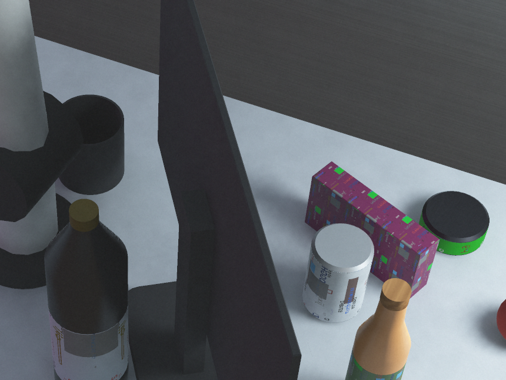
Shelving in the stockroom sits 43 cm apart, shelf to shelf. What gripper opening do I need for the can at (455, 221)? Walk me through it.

Depth ~ 165.1 cm
Endpoints: (421, 214), (486, 232)
Apparent size = sqrt((486 - 421)**2 + (232 - 214)**2) = 67 px
Focal length ~ 1300 px
Real size = depth * apparent size / focal length = 165.1 * 67 / 1300 = 8.5 cm
